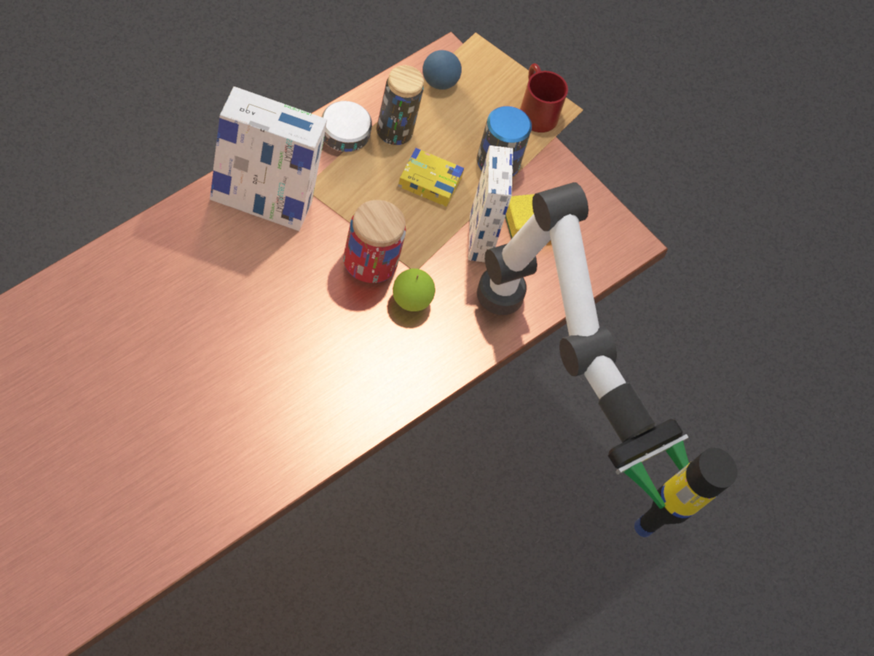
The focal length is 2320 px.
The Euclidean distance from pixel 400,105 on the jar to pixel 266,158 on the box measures 0.27m.
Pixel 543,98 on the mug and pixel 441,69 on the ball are 0.19m apart.
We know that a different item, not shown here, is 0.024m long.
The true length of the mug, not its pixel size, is 0.1m.
